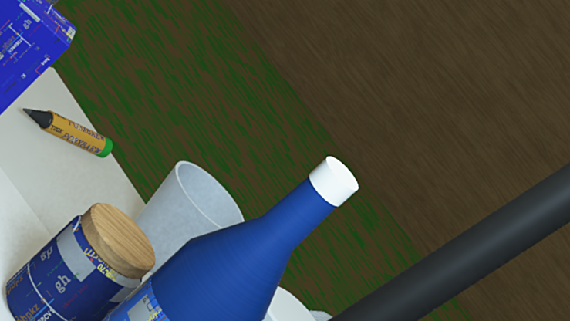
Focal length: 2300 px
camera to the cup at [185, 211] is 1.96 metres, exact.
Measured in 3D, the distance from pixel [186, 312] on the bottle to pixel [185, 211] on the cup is 0.4 metres.
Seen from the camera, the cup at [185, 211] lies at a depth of 1.96 metres.
